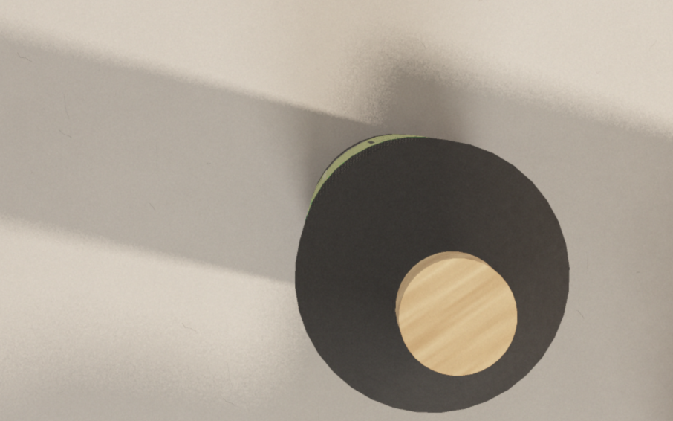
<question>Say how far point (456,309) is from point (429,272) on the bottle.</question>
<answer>Roughly 1.2 cm</answer>
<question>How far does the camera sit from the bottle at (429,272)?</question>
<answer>Roughly 29.9 cm</answer>
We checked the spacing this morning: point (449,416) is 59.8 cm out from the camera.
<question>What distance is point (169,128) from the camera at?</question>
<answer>Roughly 58.7 cm</answer>
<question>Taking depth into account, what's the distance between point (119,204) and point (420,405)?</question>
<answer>Roughly 27.3 cm</answer>
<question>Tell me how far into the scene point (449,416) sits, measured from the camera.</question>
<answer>59.8 cm</answer>
